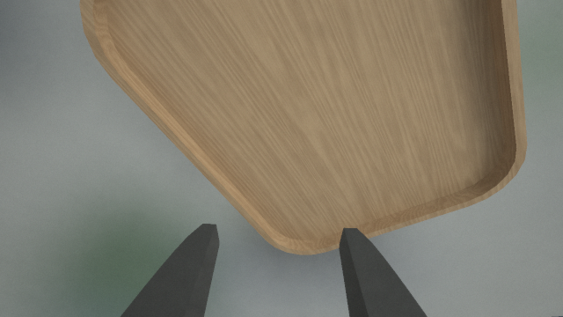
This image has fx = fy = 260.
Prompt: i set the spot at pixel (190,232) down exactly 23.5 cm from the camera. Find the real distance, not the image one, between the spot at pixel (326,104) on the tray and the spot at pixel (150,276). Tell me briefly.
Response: Straight line: 26.2 cm.

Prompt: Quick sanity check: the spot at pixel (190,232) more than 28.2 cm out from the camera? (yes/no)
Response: no

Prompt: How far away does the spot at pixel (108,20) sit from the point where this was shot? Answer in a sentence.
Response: That's 13.6 cm.

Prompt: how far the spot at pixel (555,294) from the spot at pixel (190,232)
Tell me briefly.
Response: Straight line: 38.6 cm.

